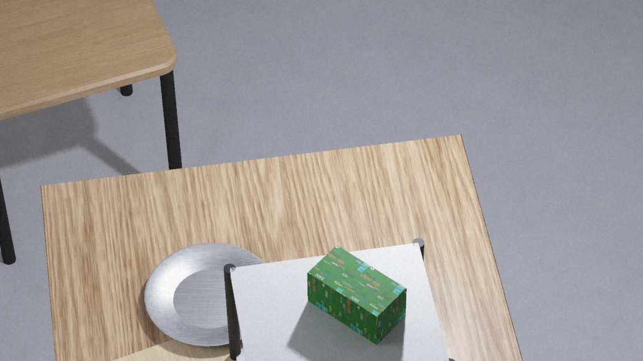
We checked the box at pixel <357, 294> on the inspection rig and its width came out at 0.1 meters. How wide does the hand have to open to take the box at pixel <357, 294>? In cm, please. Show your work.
True span ≈ 10.0 cm (your figure)
There's nothing to calculate: the width is 10.0 cm.
